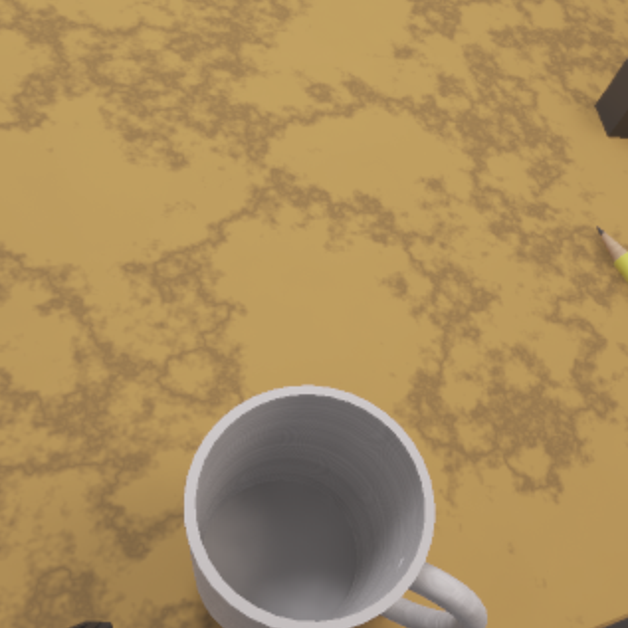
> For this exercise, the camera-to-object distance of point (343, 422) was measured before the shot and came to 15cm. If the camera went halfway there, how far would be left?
7.5cm
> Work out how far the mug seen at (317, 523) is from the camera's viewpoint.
19.2cm
